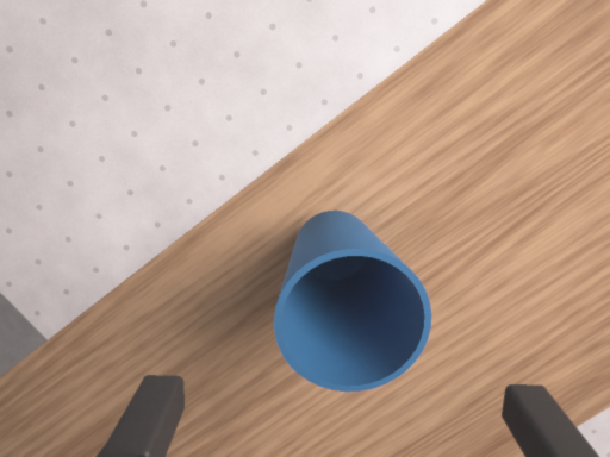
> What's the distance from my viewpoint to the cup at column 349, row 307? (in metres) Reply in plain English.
The cup at column 349, row 307 has a depth from the camera of 0.28 m.
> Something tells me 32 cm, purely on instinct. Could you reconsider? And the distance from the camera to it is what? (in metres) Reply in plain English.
The cup at column 349, row 307 sits 0.28 m from the camera.
